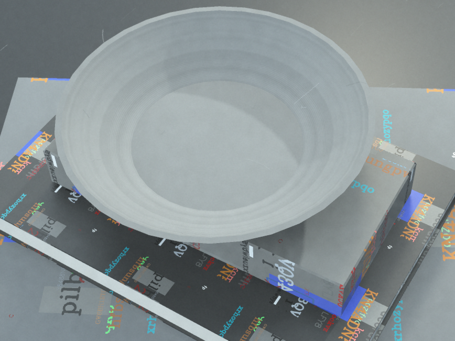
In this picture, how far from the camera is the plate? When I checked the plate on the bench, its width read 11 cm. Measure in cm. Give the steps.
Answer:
Real size = 11.0 cm, as given
Edges: (55, 124), (375, 124)
Size in the image = 375 - 55 = 320 px
Focal length ≈ 920 px
Distance from the camera = focal length × real size / size in the image = 920 × 11.0 / 320 = 31.6 cm
